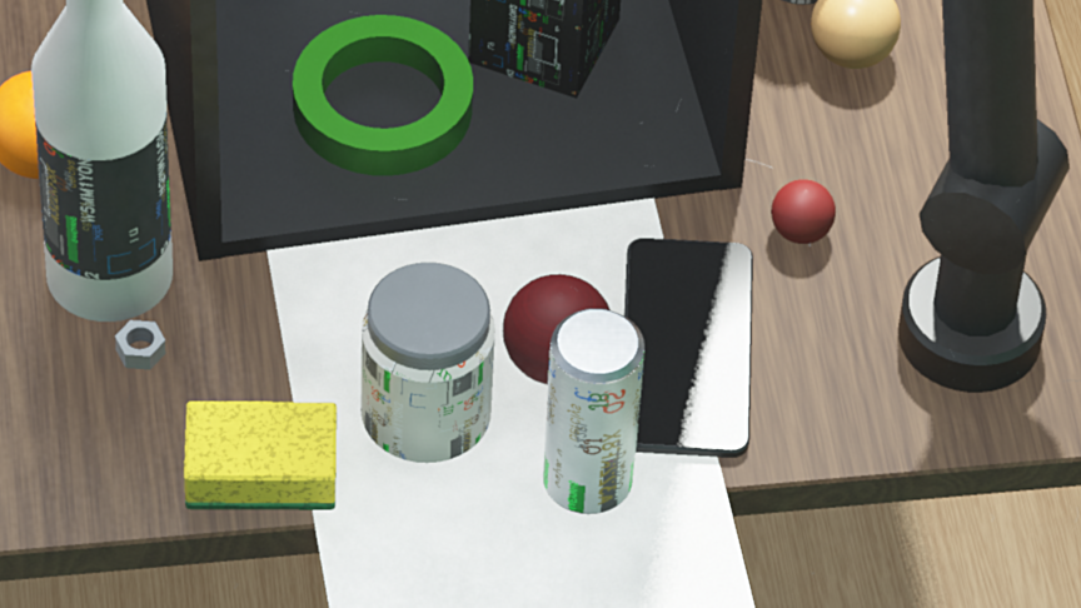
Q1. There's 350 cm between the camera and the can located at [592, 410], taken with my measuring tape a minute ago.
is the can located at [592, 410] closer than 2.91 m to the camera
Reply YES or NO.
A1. NO

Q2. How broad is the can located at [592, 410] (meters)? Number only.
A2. 0.07

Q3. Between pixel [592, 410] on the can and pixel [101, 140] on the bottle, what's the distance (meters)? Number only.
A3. 0.43

